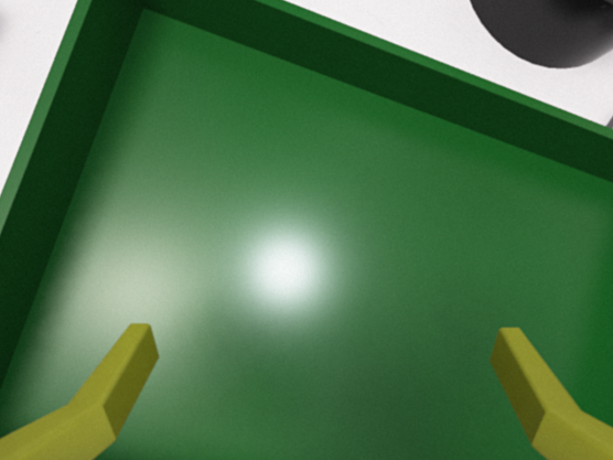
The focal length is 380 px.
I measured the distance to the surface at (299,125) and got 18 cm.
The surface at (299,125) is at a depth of 18 cm.
